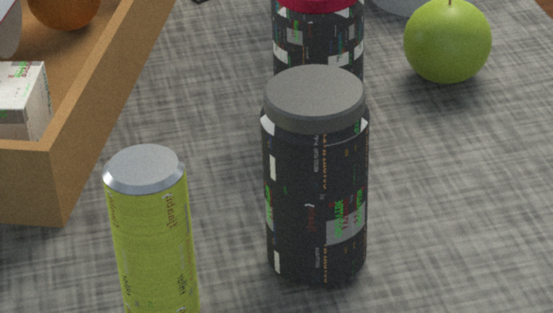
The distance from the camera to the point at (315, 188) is 691 mm.
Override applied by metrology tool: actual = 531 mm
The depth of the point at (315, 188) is 531 mm.
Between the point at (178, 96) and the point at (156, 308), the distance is 244 mm.
